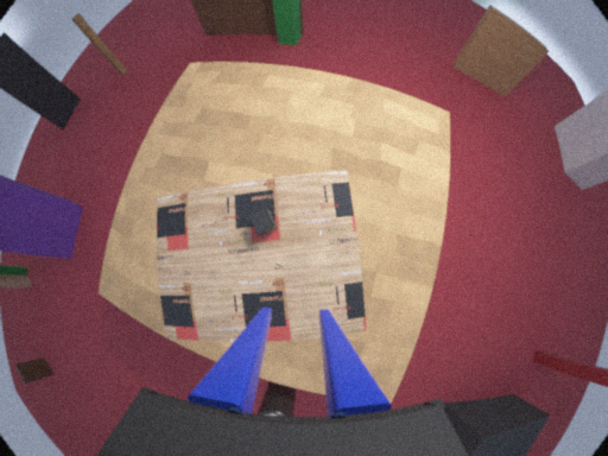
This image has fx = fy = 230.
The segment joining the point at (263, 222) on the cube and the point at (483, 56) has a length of 2.063 meters.
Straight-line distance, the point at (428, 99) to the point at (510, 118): 0.904 meters.
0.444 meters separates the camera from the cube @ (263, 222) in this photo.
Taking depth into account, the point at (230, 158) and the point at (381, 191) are 0.361 meters apart.
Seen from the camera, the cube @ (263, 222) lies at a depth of 0.444 meters.
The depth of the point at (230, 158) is 0.511 meters.
